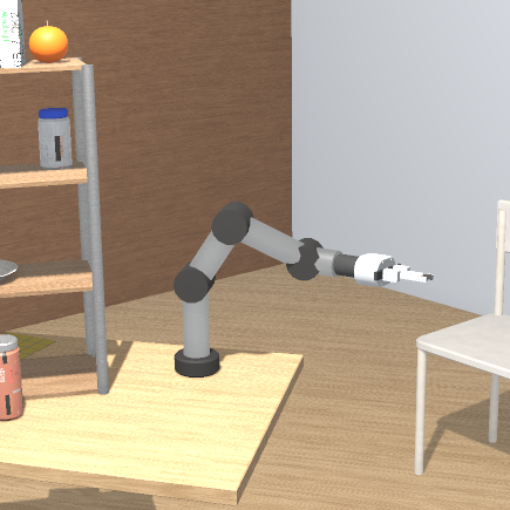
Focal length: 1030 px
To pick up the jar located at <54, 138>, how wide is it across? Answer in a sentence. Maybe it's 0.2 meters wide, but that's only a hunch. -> I'd estimate 0.06 meters.
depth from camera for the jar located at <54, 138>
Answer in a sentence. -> That's 1.93 meters.
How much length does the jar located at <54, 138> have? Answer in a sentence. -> It measures roughly 0.11 meters.
